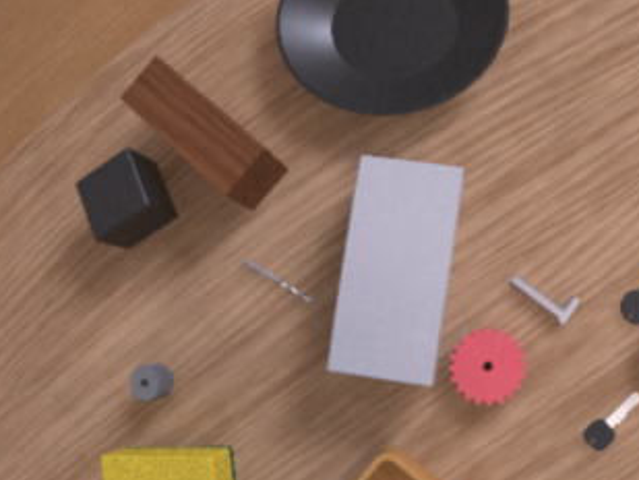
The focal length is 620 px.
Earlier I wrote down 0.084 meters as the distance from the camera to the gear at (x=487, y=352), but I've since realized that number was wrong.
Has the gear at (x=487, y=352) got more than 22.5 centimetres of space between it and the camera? Yes.
